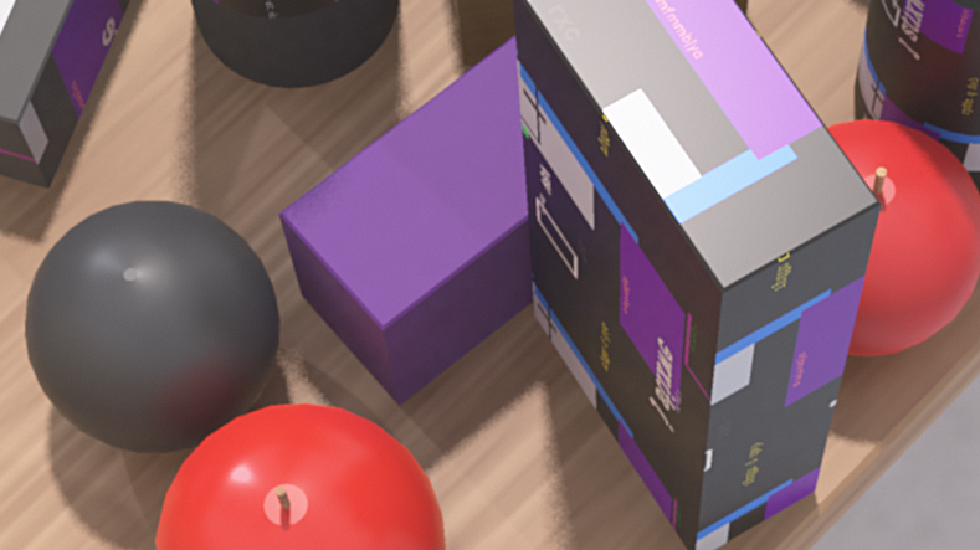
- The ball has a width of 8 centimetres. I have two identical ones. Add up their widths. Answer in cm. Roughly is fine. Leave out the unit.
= 16
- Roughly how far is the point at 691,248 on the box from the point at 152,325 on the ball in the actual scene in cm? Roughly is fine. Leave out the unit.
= 22
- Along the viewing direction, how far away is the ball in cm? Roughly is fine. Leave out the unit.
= 78
